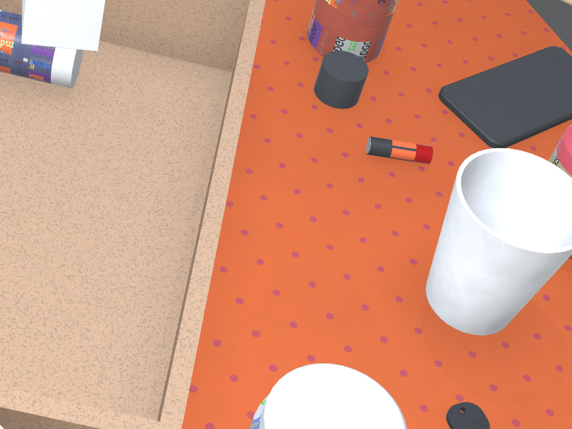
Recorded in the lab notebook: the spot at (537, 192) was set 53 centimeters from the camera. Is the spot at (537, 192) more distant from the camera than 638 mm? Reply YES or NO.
NO
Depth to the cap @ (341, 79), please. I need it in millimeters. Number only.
617
